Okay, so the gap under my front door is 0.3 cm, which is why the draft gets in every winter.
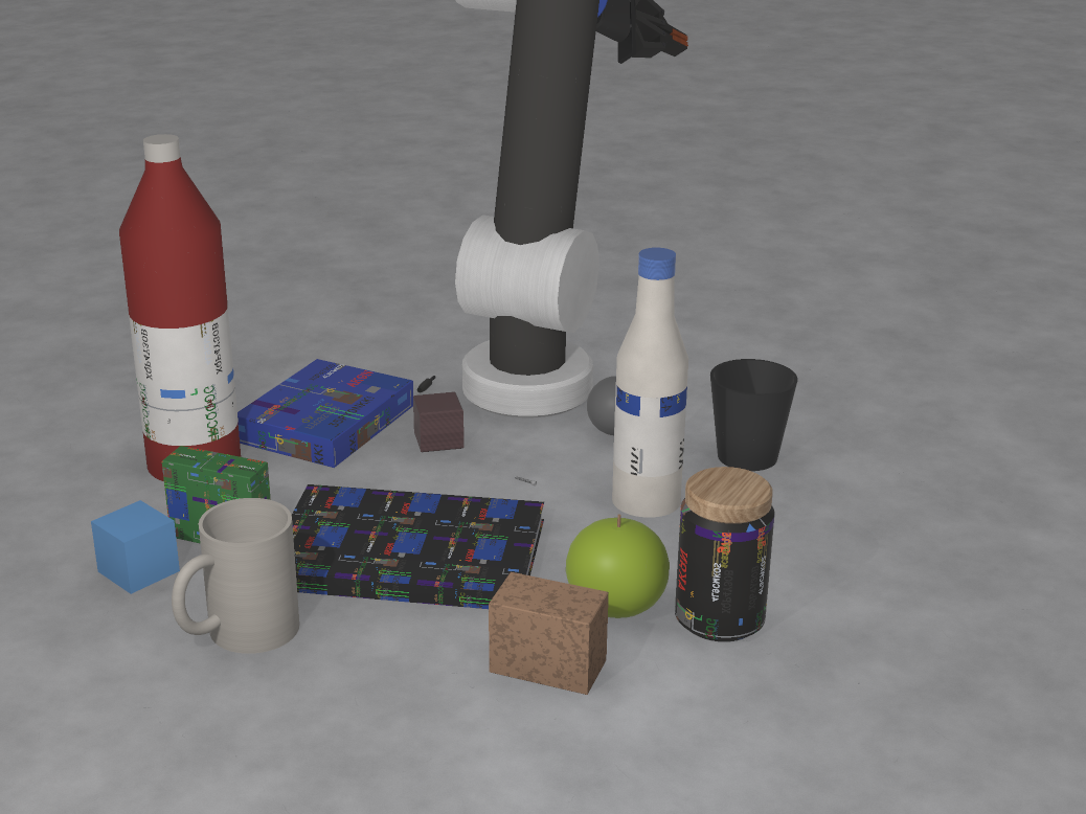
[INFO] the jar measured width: 6.8 cm
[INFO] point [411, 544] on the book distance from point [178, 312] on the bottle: 28.8 cm
